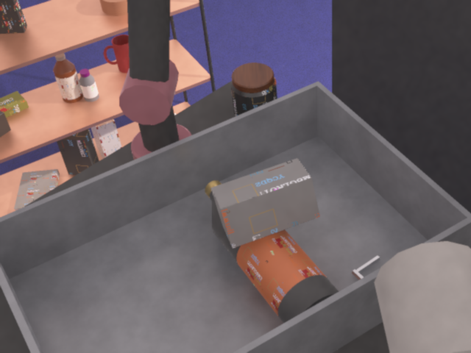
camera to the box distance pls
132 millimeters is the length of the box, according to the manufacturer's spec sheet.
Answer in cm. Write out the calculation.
Actual span ≈ 13.2 cm (as stated)
Edges: (220, 218), (313, 186)
Span in pixels = sqrt((313 - 220)^2 + (218 - 186)^2) = 98 px
Focal length ≈ 710 px
Depth = focal length * actual span / span in pixels = 710 * 13.2 / 98 = 95.6 cm
